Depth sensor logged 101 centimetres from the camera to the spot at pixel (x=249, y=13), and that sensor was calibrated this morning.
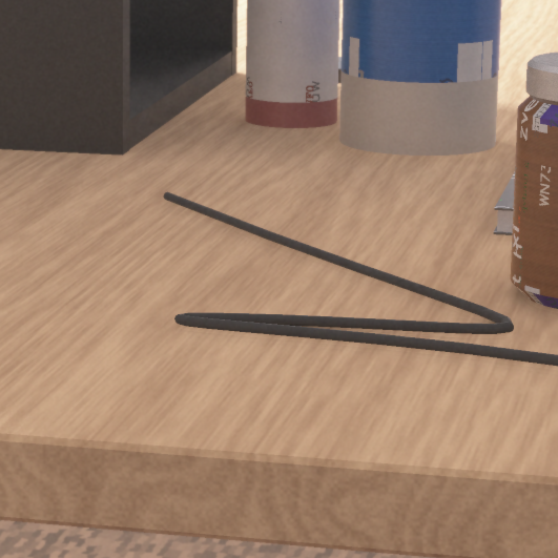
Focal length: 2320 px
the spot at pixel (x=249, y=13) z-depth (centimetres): 101
